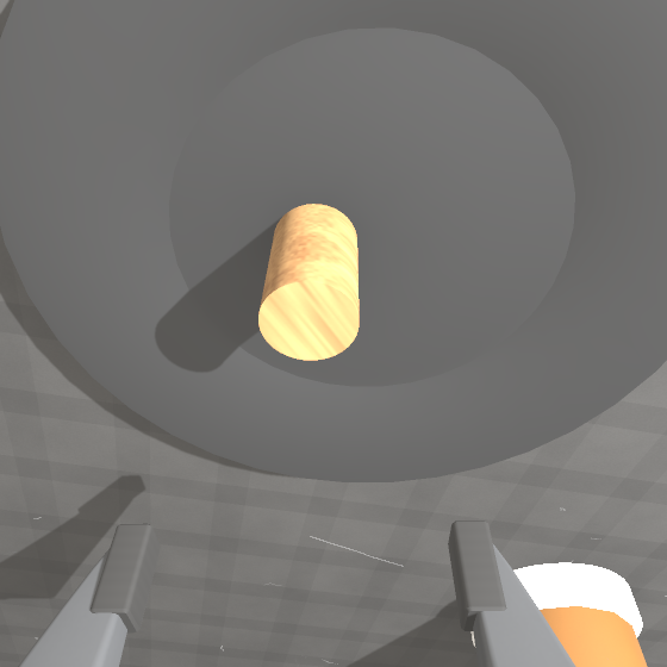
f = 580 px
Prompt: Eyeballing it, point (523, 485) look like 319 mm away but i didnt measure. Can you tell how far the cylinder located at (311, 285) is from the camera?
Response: 141 mm

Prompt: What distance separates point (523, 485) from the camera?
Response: 263 mm

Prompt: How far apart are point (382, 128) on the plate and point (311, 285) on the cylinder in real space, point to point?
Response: 50 mm

